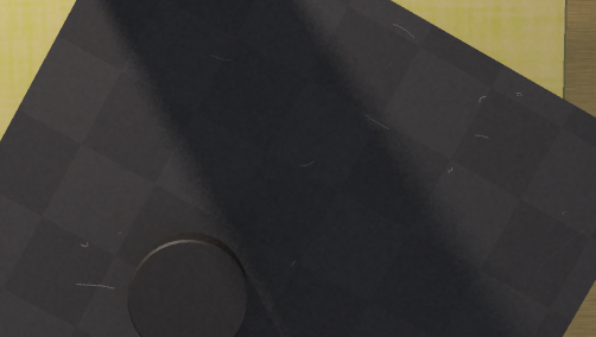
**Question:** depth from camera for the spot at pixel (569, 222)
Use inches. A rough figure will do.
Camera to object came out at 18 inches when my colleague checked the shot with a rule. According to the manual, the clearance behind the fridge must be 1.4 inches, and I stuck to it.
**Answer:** 18 inches

